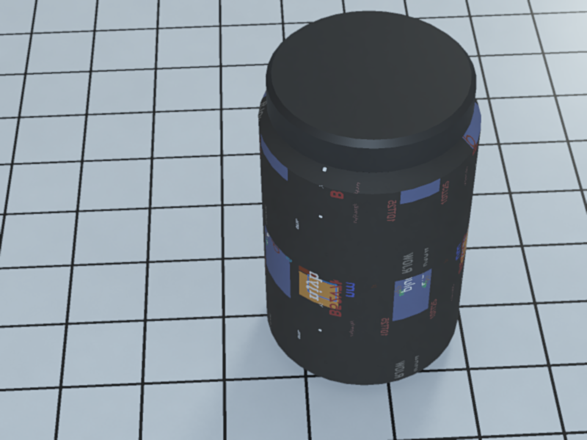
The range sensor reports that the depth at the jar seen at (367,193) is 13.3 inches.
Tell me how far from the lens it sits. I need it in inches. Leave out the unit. 13.3
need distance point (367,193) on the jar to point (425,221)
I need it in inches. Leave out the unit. 0.9
